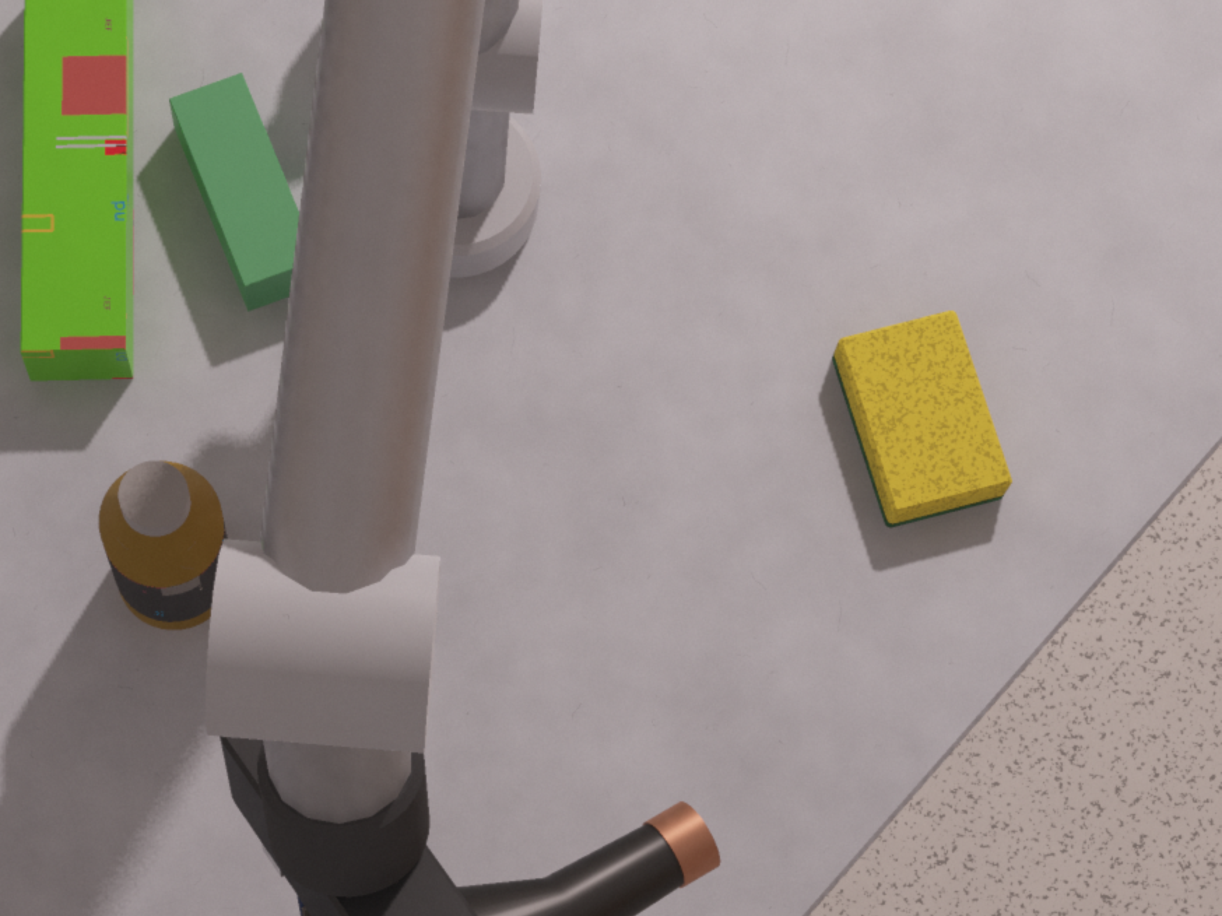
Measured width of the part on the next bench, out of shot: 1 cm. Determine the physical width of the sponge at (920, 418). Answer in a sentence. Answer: The physical width of the sponge at (920, 418) comes out to 6 cm.
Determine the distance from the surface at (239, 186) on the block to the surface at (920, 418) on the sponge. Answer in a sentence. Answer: Taking depth into account, the surface at (239, 186) on the block and the surface at (920, 418) on the sponge are 34 cm apart.
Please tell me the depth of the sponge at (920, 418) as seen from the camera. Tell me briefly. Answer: The depth of the sponge at (920, 418) is 139 cm.
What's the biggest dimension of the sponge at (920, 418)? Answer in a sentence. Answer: The longest visible dimension of the sponge at (920, 418) is 9 cm.
